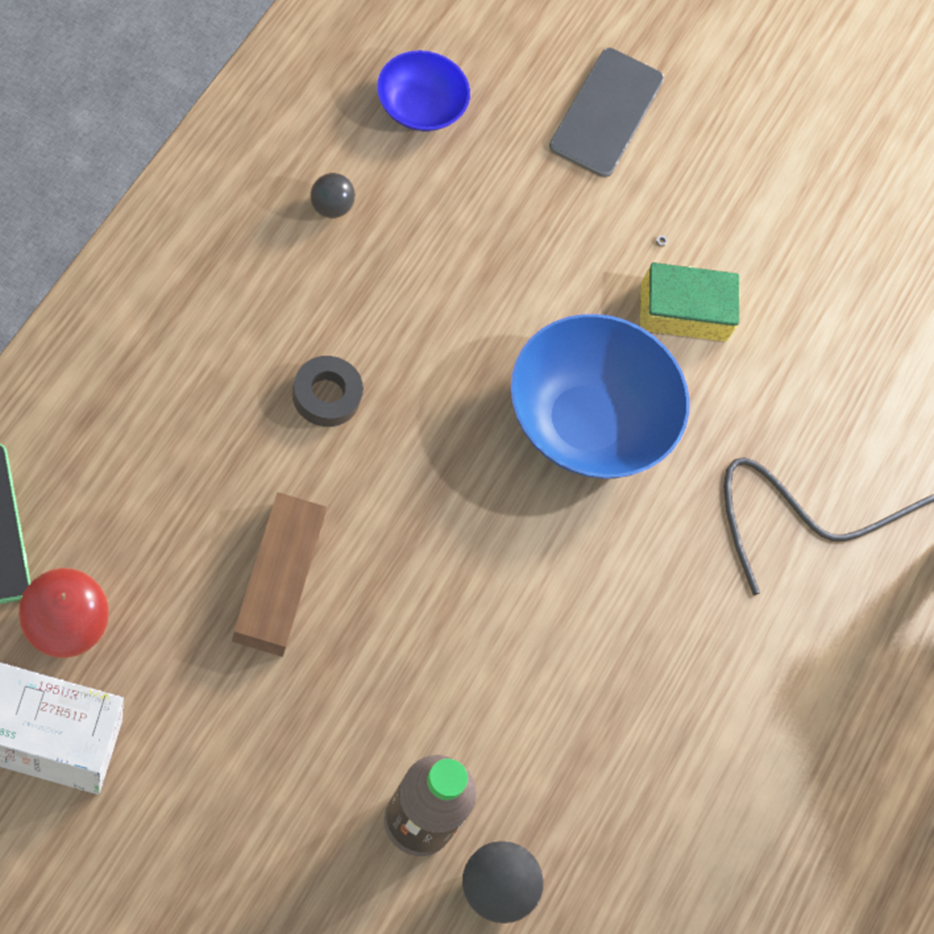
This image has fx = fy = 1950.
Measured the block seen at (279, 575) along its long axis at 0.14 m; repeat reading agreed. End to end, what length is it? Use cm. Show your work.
Real size = 14.0 cm (from the question)
Answer: 14.0 cm
